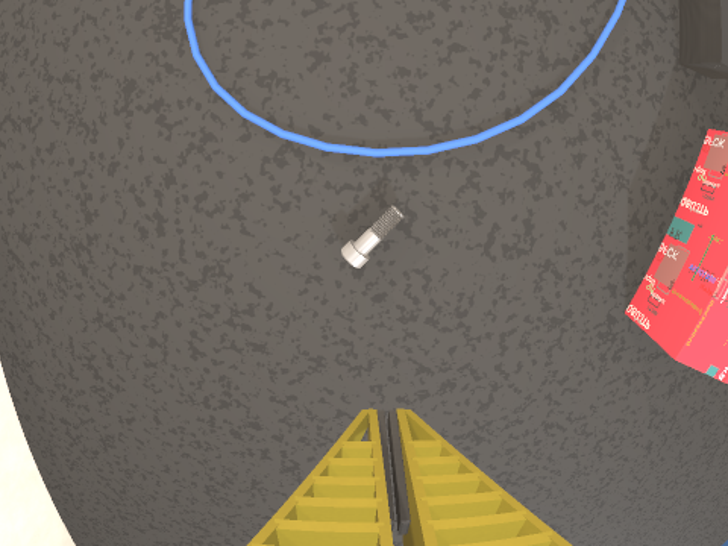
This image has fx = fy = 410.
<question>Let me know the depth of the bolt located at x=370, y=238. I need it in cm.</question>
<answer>18</answer>
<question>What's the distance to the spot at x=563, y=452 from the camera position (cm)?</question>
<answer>25.1</answer>
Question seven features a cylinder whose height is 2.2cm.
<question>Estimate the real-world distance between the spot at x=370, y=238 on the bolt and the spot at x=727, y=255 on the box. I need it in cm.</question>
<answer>17.9</answer>
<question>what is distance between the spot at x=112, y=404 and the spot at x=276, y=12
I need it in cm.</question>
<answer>25.8</answer>
